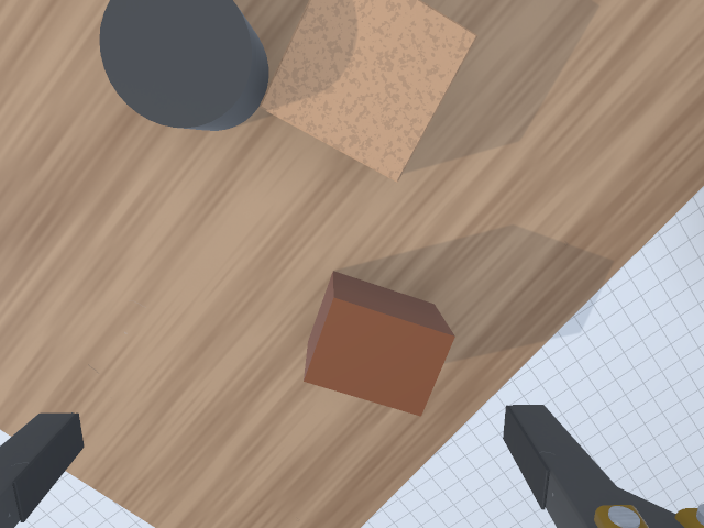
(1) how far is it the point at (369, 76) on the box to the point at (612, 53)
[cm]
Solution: about 11.9 cm
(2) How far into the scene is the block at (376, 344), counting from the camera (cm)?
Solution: about 20.8 cm
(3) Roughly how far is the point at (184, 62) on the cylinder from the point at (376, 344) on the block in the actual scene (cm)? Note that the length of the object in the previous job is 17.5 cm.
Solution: about 13.1 cm
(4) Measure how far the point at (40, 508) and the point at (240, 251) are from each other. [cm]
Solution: about 18.6 cm
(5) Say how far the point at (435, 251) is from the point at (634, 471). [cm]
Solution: about 17.8 cm
